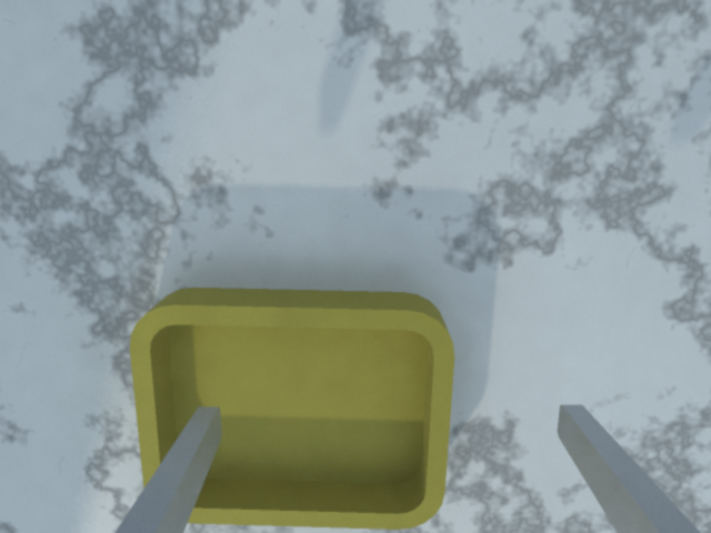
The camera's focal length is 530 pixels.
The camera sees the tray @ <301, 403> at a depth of 216 millimeters.
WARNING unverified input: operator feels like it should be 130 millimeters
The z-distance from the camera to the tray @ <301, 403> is 216 millimeters.
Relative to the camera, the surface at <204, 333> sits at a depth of 208 millimeters.
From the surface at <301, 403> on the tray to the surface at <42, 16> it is 169 millimeters.
